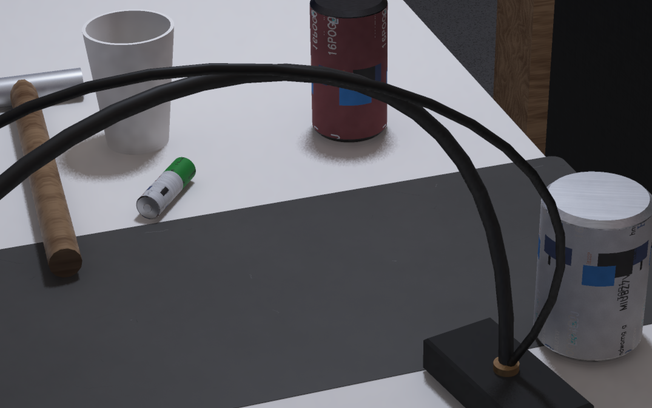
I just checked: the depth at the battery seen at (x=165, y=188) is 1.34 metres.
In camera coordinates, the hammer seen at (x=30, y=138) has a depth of 1.41 metres.
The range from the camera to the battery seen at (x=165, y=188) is 1.34 metres.
